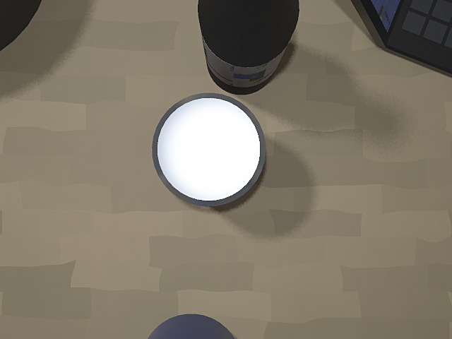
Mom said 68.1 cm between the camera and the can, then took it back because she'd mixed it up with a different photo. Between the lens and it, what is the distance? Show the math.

True size ≈ 7.3 cm
Endpoints: (152, 149), (265, 149)
Apparent size = 265 − 152 = 113 px
Focal length ≈ 520 px
Depth = focal length × true size / apparent size = 520 × 7.3 / 113 = 33.6 cm
